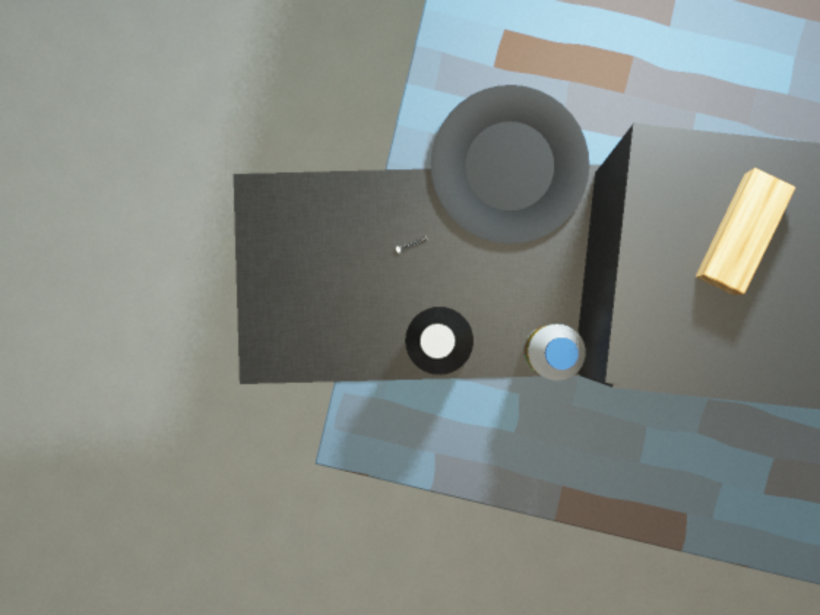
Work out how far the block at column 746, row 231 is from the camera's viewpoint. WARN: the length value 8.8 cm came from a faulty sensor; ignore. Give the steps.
Physical size ≈ 9.7 cm
Edge pixels: (719, 286), (771, 177)
Size in pixels = √((771 − 719)² + (286 − 177)²) = 121 px
Focal length ≈ 960 px
Depth = focal length × physical size / size in pixels = 960 × 9.7 / 121 = 77.0 cm
